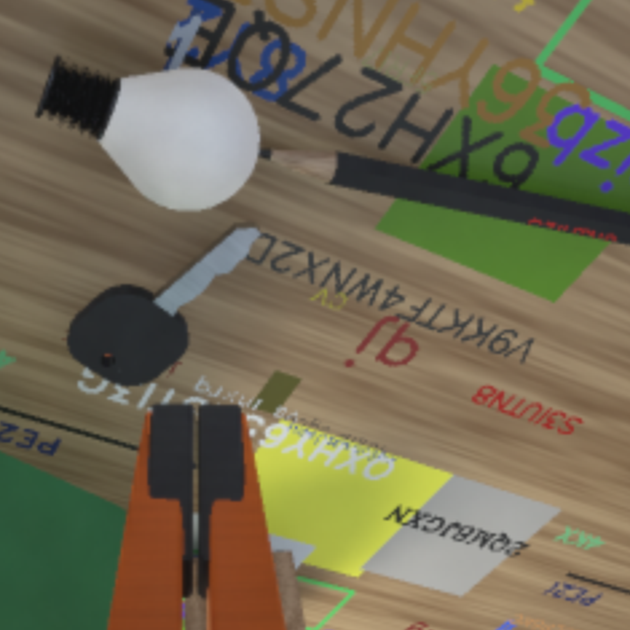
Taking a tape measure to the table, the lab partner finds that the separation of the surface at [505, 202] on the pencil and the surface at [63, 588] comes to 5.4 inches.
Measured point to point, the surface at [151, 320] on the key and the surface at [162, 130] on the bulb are 2.4 inches apart.
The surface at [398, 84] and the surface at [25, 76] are 2.9 inches apart.
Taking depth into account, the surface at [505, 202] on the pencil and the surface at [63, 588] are 5.4 inches apart.
